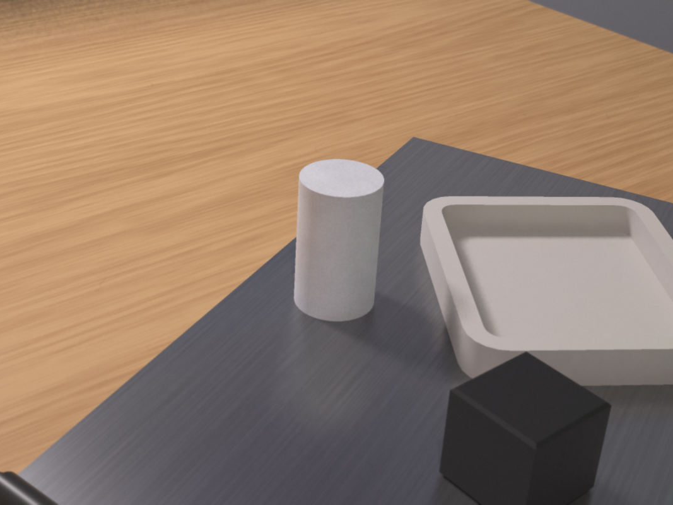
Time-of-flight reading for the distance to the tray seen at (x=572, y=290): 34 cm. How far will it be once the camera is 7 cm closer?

27 cm

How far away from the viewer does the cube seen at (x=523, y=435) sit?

24.1 cm

